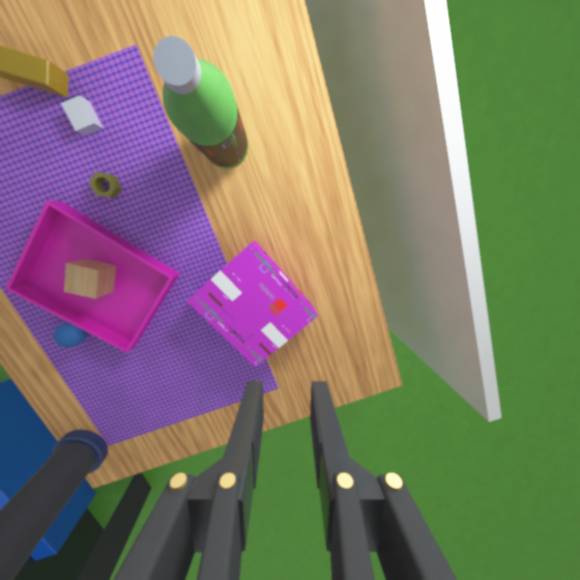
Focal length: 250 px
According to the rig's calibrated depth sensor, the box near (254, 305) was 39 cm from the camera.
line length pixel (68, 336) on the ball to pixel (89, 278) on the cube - 11 cm
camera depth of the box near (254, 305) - 39 cm
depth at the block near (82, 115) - 34.3 cm
